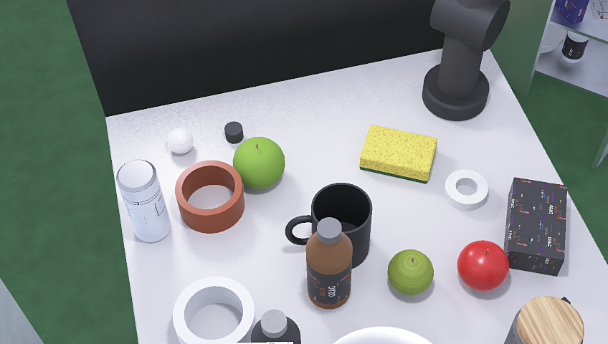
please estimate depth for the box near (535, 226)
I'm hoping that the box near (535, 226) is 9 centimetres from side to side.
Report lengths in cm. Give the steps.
Physical size ≈ 7.9 cm
Edges: (506, 224), (565, 229)
Apparent size = √((565 - 506)² + (229 - 224)²) = 59 px
Focal length ≈ 820 px
Depth = focal length × physical size / apparent size = 820 × 7.9 / 59 = 109.8 cm
